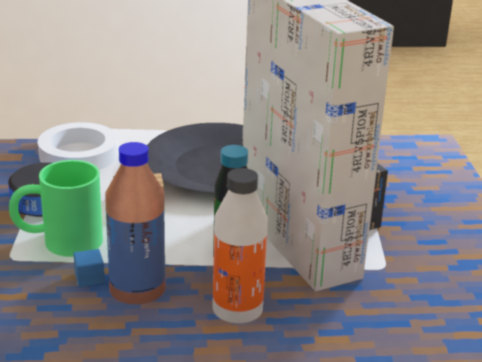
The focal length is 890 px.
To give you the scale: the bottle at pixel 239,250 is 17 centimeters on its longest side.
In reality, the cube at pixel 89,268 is 3 centimeters wide.
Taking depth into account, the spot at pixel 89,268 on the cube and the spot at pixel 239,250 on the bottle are 19 centimeters apart.
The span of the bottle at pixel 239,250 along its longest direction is 17 centimeters.
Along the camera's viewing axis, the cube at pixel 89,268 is 99 centimeters out.
